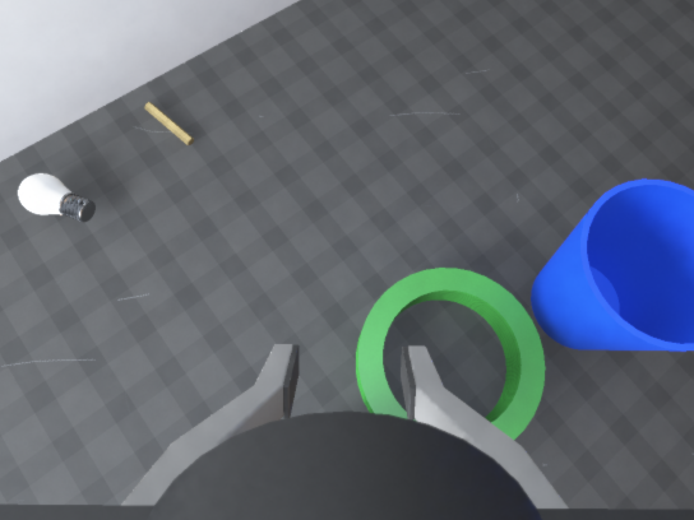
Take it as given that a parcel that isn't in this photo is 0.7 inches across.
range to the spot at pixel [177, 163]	12.8 inches
